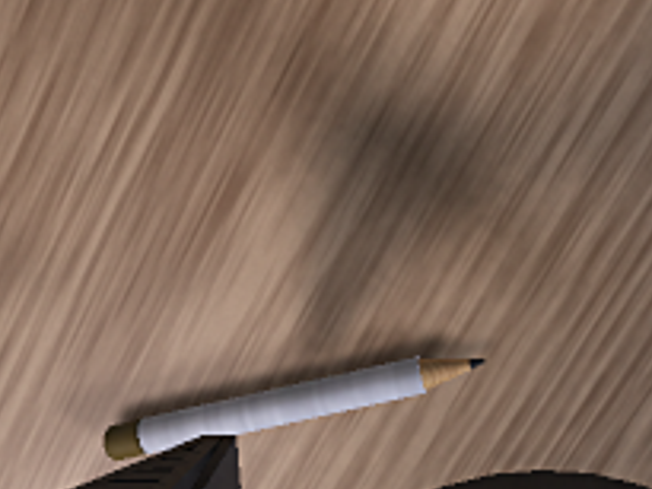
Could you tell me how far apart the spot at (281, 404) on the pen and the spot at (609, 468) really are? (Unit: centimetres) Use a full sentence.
A string stretched from the spot at (281, 404) on the pen to the spot at (609, 468) would measure 8 centimetres.
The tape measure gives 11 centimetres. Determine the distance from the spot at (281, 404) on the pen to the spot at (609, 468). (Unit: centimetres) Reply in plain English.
Straight-line distance, the spot at (281, 404) on the pen to the spot at (609, 468): 11 centimetres.
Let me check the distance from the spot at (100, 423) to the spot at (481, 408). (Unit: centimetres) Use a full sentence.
The Euclidean distance from the spot at (100, 423) to the spot at (481, 408) measures 12 centimetres.
